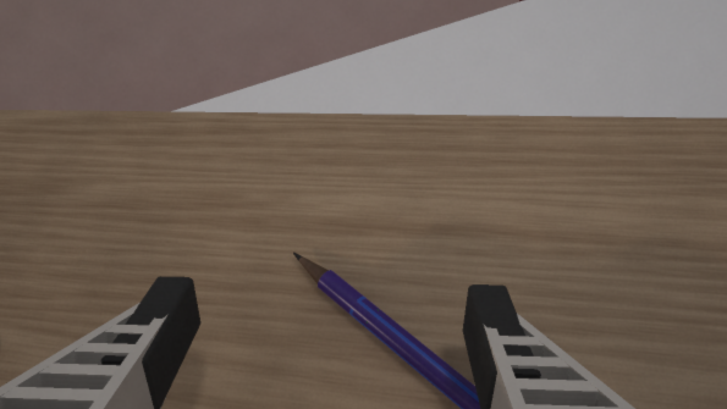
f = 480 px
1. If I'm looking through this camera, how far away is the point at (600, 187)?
Maybe 168 mm.
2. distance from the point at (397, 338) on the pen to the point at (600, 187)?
I'd say 89 mm.
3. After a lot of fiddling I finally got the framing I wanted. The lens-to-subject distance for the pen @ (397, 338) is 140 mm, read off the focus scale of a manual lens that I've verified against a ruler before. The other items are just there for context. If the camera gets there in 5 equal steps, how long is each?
Going by the figure you gave, it's 28 mm.
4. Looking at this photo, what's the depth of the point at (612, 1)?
The depth is 220 mm.
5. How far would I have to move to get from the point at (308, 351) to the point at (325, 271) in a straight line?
It comes to 25 mm.
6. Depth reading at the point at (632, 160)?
It's 172 mm away.
